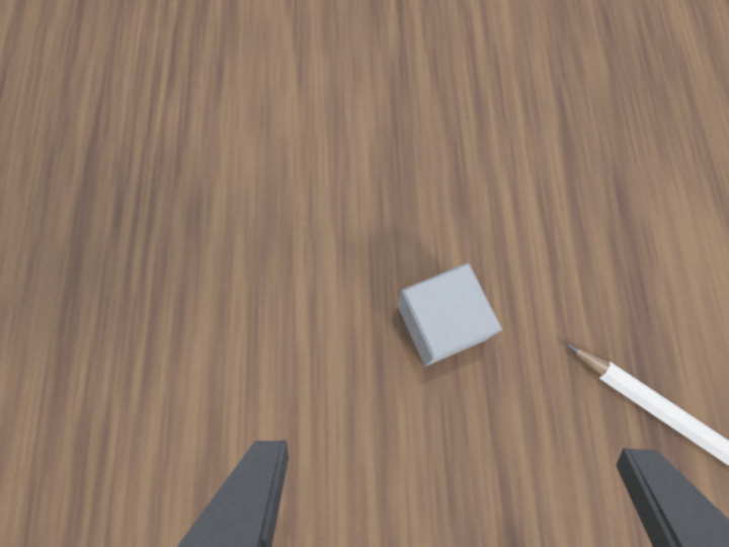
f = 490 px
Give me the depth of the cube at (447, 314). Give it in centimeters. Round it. The range from the camera to the cube at (447, 314) is 23 centimeters.
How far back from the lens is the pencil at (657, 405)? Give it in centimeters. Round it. The camera sees the pencil at (657, 405) at a depth of 25 centimeters.
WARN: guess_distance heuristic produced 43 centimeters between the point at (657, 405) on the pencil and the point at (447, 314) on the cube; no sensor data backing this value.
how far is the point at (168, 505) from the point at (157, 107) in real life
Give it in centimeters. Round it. The distance from the point at (157, 107) to the point at (168, 505) is 23 centimeters.
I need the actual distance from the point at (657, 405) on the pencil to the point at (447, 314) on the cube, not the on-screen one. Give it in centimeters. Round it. The direct distance between the point at (657, 405) on the pencil and the point at (447, 314) on the cube works out to 12 centimeters.
